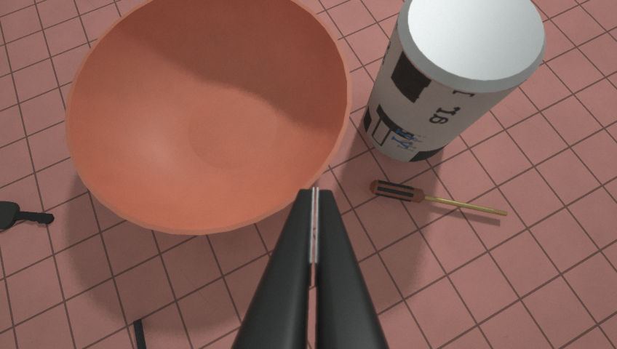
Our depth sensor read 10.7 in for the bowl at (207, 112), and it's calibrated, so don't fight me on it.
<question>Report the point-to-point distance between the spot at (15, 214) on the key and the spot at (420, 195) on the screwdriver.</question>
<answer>14.3 in</answer>
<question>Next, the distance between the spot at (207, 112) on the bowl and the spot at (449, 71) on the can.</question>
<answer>8.5 in</answer>
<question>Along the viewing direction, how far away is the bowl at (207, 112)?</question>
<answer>10.7 in</answer>
